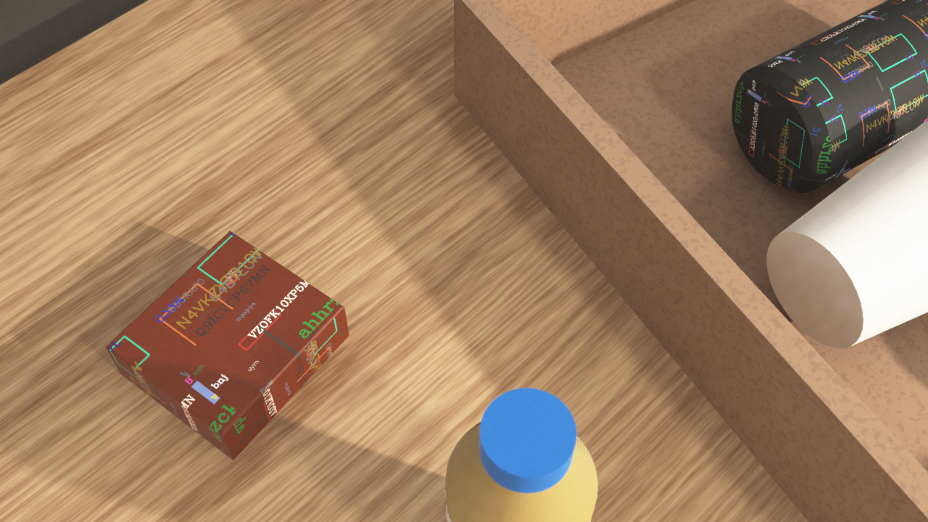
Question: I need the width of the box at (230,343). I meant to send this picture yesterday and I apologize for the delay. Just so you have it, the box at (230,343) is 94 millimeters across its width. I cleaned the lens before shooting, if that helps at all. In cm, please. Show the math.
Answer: True size = 9.4 cm, as given
Answer: 9.4 cm
